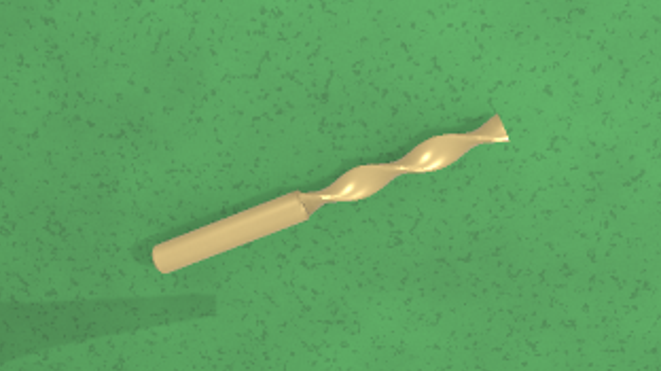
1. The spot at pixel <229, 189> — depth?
20.1 centimetres.
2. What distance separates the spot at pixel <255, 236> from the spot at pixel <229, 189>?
Around 1.6 centimetres, point to point.
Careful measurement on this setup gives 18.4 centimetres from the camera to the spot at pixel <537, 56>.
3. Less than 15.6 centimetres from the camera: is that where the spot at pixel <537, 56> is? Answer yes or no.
No.
